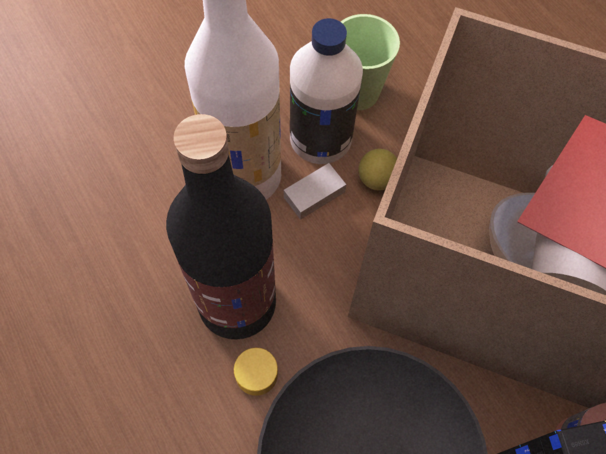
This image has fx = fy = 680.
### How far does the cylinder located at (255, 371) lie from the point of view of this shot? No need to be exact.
The camera sees the cylinder located at (255, 371) at a depth of 0.61 meters.

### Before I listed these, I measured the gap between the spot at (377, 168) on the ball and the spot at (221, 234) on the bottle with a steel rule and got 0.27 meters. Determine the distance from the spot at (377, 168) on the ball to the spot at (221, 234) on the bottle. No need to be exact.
A straight line from the spot at (377, 168) on the ball to the spot at (221, 234) on the bottle would be 0.27 meters long.

